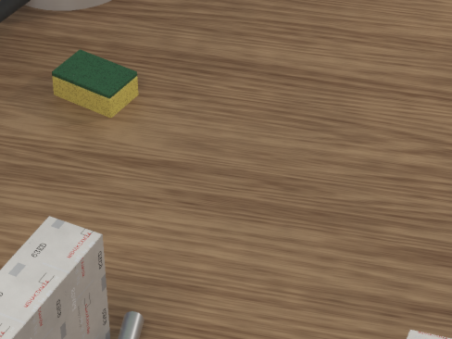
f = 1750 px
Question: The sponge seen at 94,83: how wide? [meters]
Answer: Probably around 0.06 m.

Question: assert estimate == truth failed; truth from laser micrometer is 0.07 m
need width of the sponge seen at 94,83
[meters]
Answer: 0.07 m

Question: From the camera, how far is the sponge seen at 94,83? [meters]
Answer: The depth is 2.26 m.

